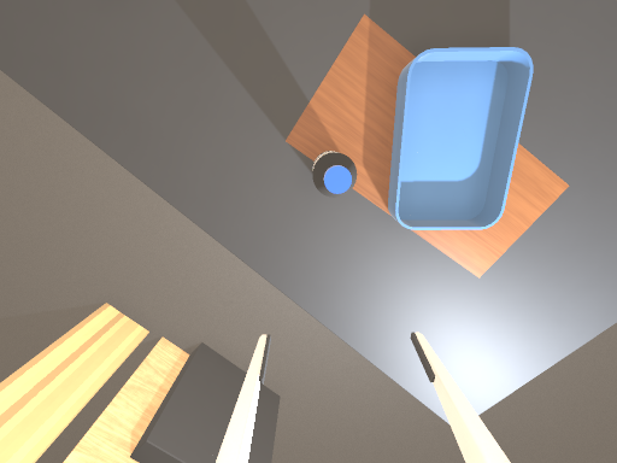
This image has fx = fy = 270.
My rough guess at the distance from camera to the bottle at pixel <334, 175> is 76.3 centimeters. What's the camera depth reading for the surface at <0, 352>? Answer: 169.1 centimeters
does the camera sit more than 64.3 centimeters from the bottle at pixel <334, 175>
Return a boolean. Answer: false
